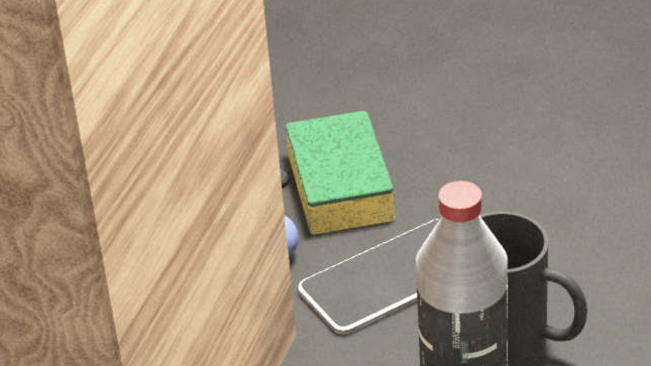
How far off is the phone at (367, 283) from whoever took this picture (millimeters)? 1590
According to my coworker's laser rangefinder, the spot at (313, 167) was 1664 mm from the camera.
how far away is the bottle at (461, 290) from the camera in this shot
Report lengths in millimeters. 1375
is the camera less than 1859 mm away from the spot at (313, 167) yes
